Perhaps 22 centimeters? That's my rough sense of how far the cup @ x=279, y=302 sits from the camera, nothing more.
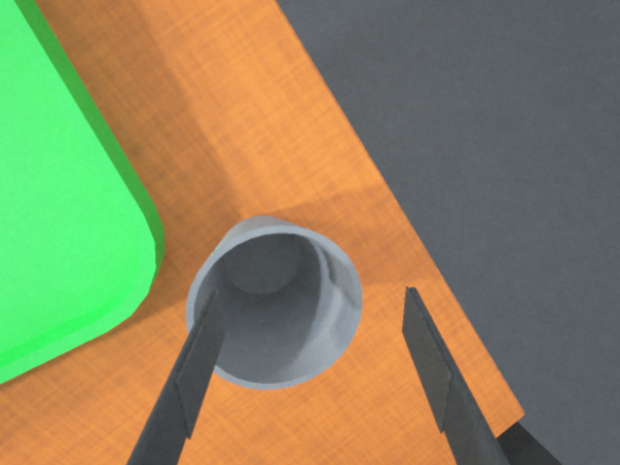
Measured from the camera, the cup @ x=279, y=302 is 21.3 centimeters away.
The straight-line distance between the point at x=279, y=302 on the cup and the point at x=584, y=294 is 129.3 centimeters.
